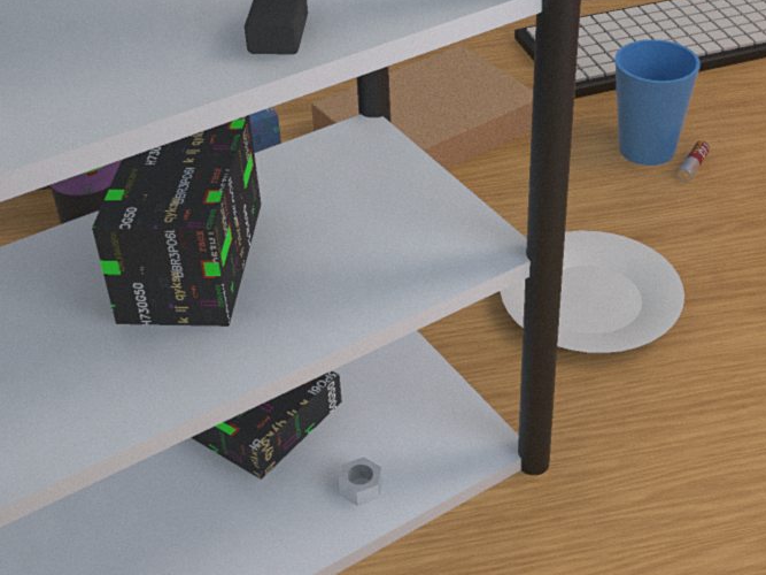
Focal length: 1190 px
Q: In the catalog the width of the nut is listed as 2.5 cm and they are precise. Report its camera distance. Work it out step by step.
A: Physical size ~ 2.5 cm (your figure)
Endpoints: (339, 481), (381, 481)
Size in the image = 381 - 339 = 42 px
Distance = focal length * physical size / size in the image = 1190 * 2.5 / 42 = 70.8 cm
